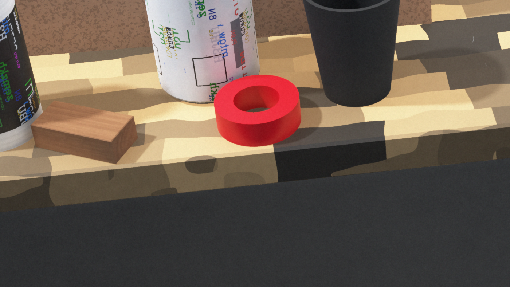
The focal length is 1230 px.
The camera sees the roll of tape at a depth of 82.1 cm.
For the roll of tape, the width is 5.7 cm.
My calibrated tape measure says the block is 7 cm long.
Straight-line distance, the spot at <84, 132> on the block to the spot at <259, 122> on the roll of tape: 11.8 cm.
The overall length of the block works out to 7 cm.
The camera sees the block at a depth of 82.7 cm.
